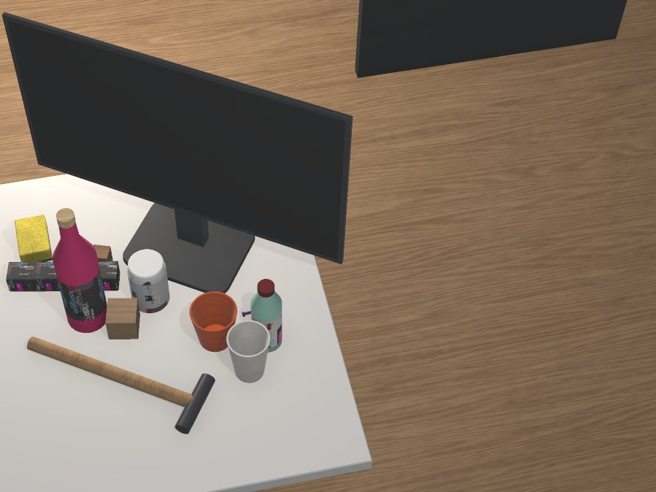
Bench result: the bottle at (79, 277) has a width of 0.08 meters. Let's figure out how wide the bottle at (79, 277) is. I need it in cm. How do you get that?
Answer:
Physical size ~ 8.0 cm (your figure)
No estimate is needed, so the answer is 8.0 cm.
